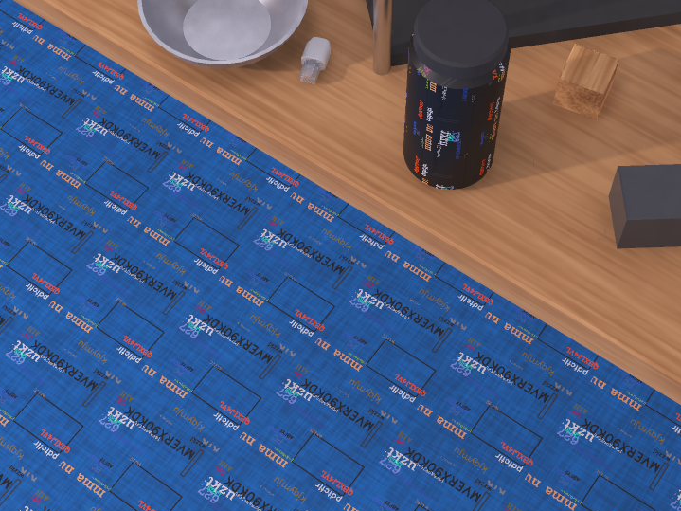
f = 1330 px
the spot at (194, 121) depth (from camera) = 196 centimetres
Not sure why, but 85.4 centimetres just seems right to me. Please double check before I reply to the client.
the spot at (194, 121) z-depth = 196 centimetres
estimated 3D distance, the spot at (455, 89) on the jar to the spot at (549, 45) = 19.2 centimetres
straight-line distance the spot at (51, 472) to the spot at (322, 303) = 41.9 centimetres
